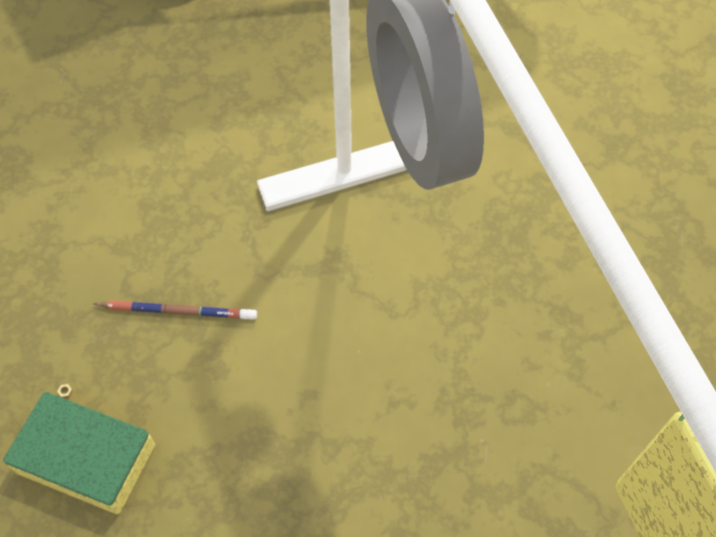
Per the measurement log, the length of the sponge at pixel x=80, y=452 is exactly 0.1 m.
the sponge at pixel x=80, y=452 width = 0.064 m
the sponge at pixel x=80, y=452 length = 0.1 m
